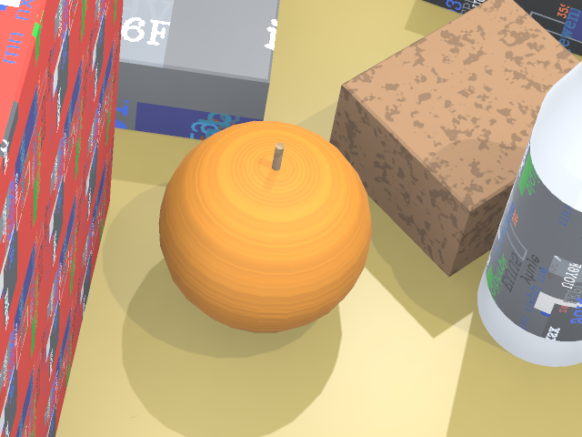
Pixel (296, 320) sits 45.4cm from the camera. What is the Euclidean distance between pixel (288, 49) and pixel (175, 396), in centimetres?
around 11.5cm
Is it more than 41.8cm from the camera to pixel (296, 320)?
yes
